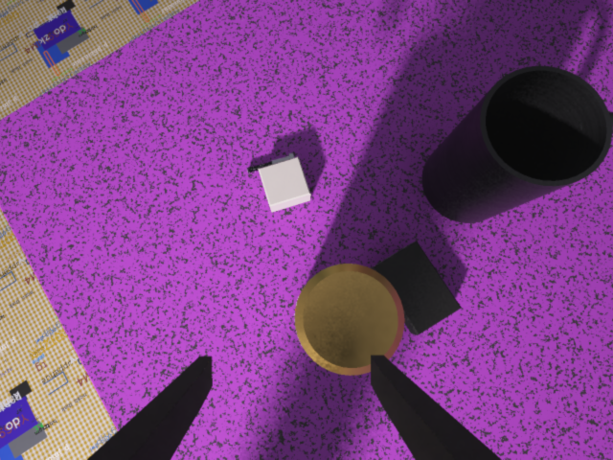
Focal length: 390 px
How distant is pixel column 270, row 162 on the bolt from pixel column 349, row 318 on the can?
Roughly 7.3 inches
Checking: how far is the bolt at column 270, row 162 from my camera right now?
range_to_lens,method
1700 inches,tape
Roughly 13.1 inches. The 1700 inches figure must have the wrong number or unit.
